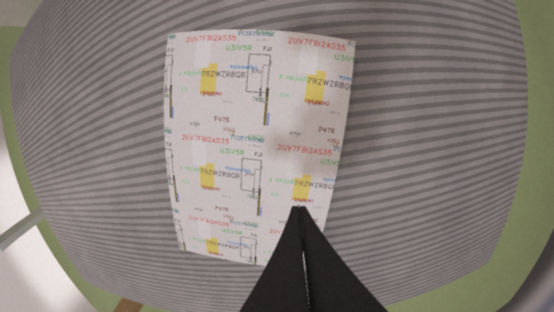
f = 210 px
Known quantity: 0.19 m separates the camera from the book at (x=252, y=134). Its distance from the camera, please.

0.19 m.

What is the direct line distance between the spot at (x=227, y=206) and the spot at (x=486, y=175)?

0.36 m.

